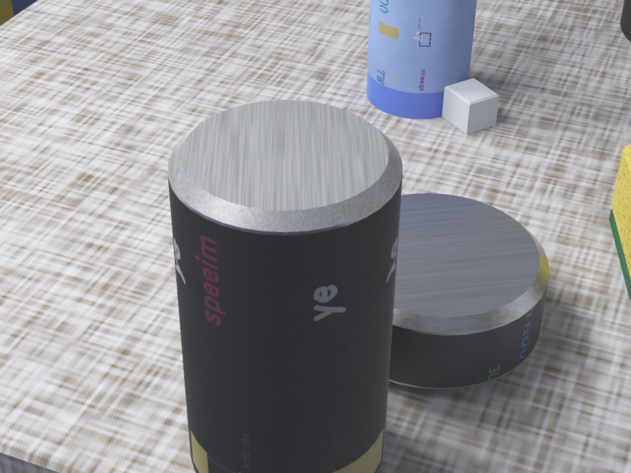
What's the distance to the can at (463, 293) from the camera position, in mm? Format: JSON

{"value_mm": 402}

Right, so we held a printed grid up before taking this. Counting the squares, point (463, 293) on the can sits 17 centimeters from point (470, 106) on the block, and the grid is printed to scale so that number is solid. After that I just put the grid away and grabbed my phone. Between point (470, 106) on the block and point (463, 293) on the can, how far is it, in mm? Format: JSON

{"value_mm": 170}

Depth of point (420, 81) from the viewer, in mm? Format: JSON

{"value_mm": 559}

